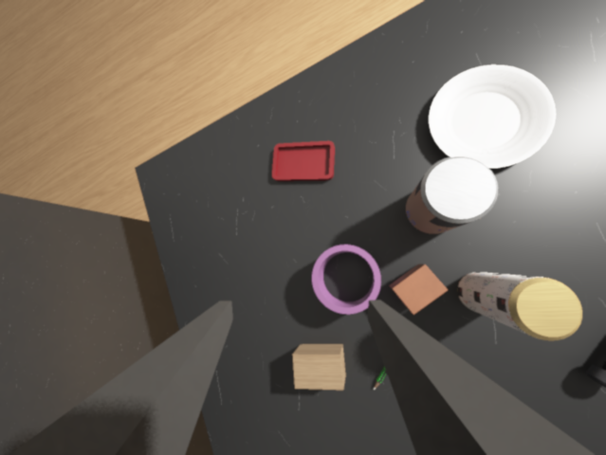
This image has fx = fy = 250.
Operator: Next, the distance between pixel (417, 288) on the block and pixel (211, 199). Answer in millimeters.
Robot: The straight-line distance between pixel (417, 288) on the block and pixel (211, 199) is 370 mm.
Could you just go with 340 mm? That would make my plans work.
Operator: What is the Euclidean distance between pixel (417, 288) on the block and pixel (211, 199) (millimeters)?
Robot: The 3D distance between pixel (417, 288) on the block and pixel (211, 199) comes to 370 mm.
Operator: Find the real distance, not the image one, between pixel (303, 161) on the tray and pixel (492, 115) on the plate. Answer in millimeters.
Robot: The vector from pixel (303, 161) on the tray to pixel (492, 115) on the plate has a length of 286 mm.
